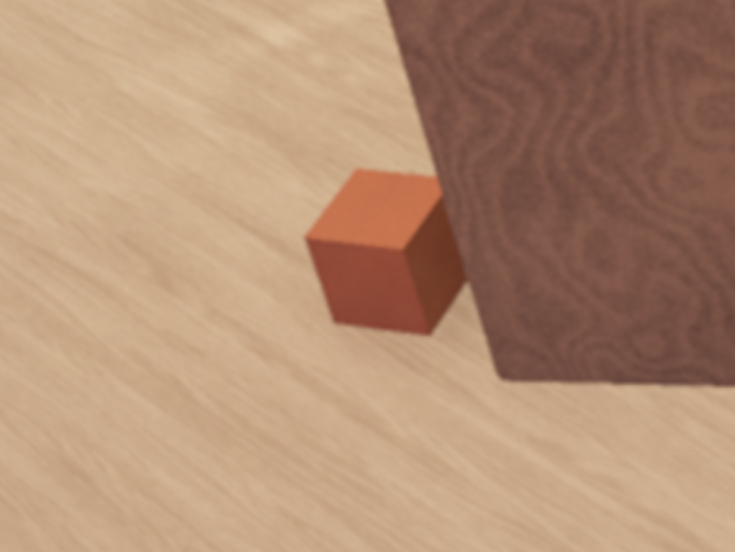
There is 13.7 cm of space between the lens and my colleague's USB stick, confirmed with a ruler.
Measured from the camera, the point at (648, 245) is 118 cm away.
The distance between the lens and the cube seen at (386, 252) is 128.4 cm.
